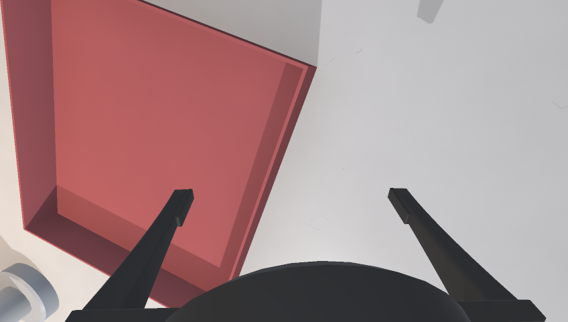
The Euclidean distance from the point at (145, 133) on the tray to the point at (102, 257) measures 148 mm.
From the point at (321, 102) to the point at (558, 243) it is 183 mm.
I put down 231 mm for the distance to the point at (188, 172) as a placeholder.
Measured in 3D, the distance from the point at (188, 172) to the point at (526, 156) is 245 mm.
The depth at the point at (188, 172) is 227 mm.
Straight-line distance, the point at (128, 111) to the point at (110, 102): 19 mm.
